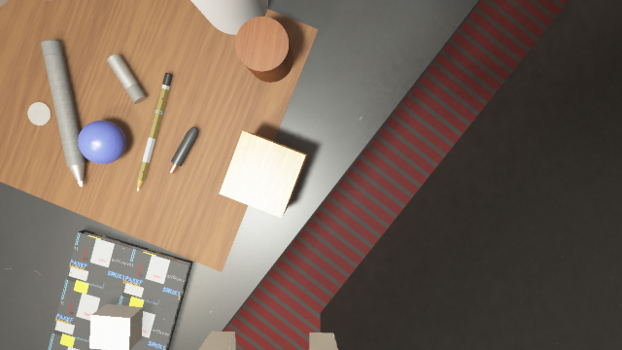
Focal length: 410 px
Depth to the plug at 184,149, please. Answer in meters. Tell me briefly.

0.415 meters, roughly.

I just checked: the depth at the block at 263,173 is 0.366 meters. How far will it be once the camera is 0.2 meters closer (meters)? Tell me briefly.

That would be 0.166 meters.

